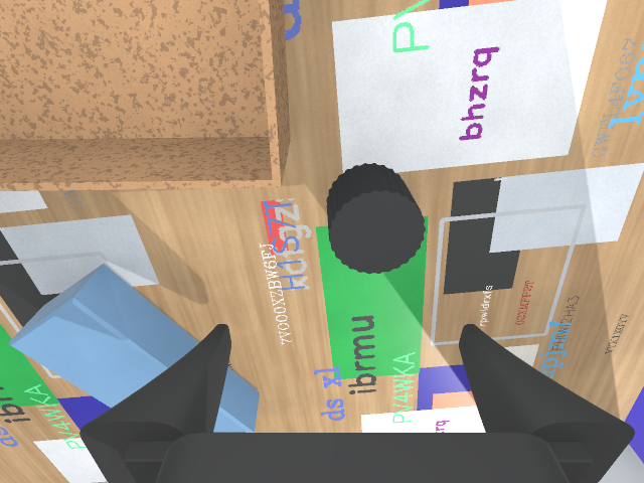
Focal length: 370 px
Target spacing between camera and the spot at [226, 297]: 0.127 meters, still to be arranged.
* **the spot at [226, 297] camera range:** 0.163 meters.
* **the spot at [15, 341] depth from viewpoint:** 0.142 meters.
